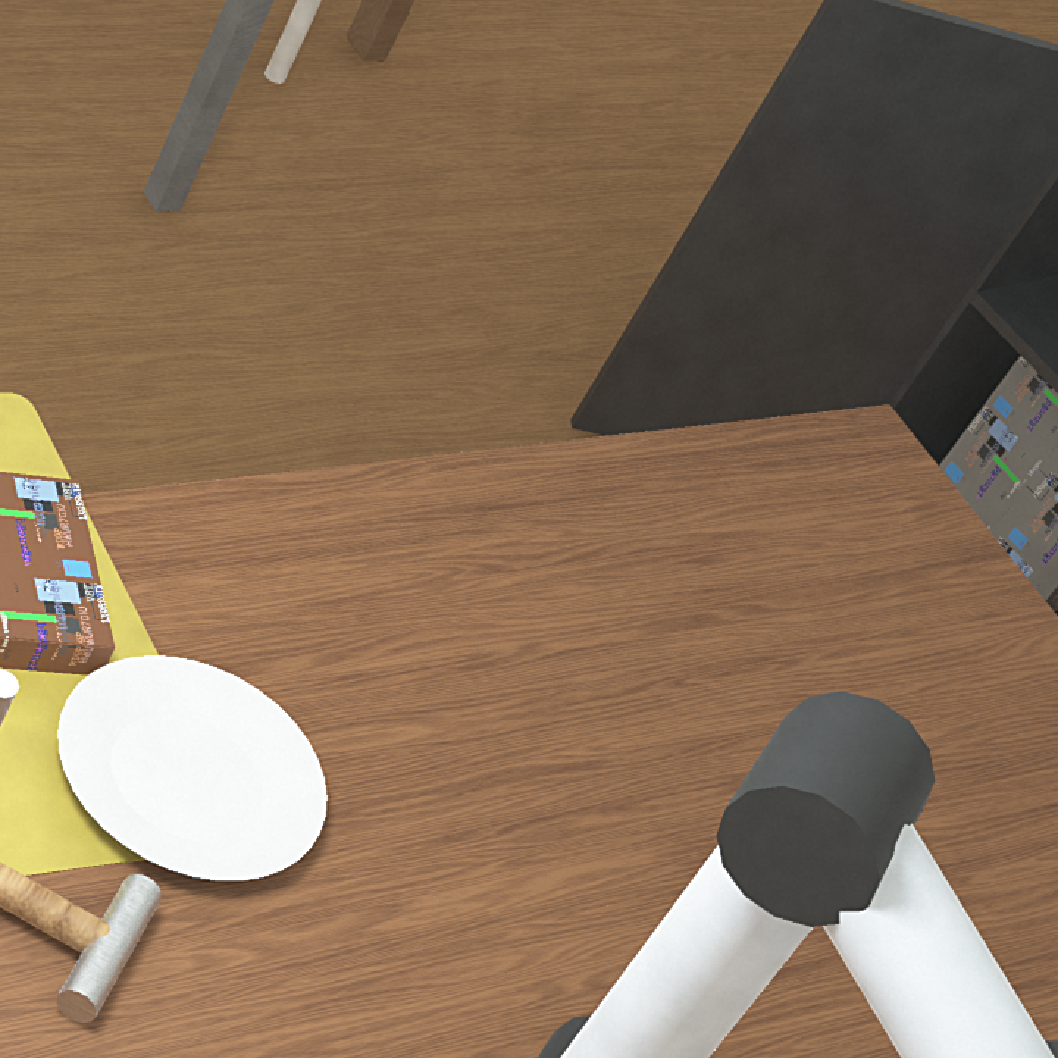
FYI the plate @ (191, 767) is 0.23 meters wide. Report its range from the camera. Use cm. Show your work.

Real size = 23.0 cm (given)
Opposite edges: (65, 704), (319, 831)
Size in pixels = √((319 − 65)² + (831 − 704)²) = 284 px
Focal length ≈ 2860 px
Depth = focal length × real size / size in pixels = 2860 × 23.0 / 284 = 231.6 cm
